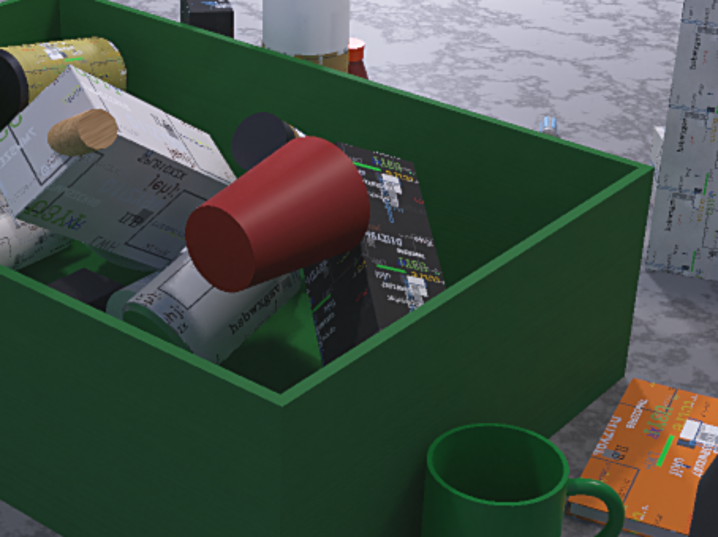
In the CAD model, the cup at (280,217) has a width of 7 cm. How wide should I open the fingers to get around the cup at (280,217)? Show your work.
True size = 7.0 cm (your figure)
There's nothing to calculate: the width is 7.0 cm.
